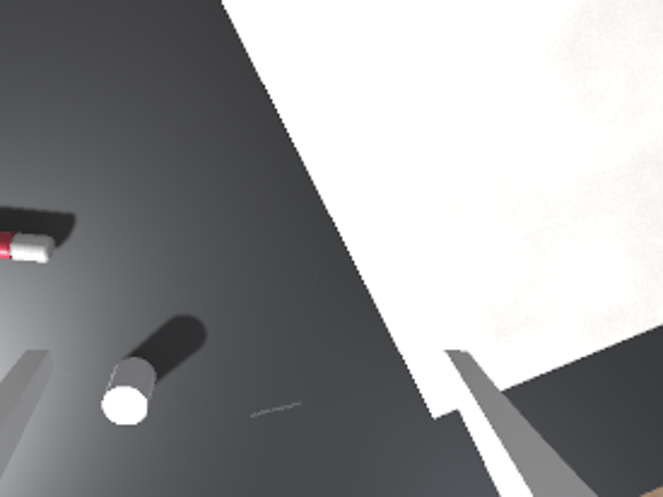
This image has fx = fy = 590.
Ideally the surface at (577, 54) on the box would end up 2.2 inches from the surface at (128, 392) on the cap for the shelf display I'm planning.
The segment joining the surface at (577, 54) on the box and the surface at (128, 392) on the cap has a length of 7.7 inches.
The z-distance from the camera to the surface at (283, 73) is 6.3 inches.
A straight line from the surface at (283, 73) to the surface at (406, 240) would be 2.5 inches long.
